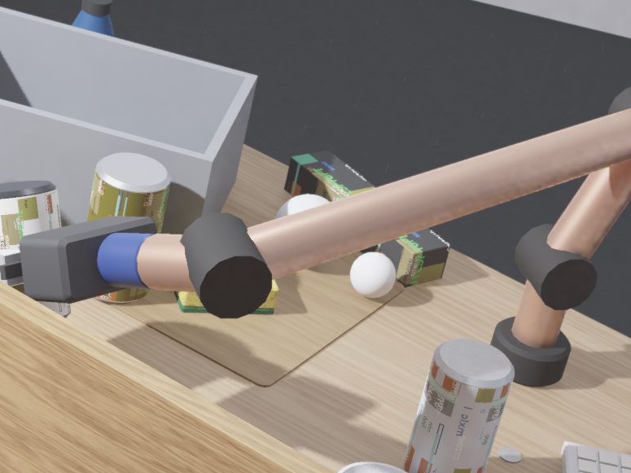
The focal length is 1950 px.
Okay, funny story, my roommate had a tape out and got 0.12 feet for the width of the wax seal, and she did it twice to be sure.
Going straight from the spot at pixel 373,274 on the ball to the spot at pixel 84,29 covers 1.3 feet.
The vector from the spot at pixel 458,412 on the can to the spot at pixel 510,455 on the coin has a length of 0.5 feet.
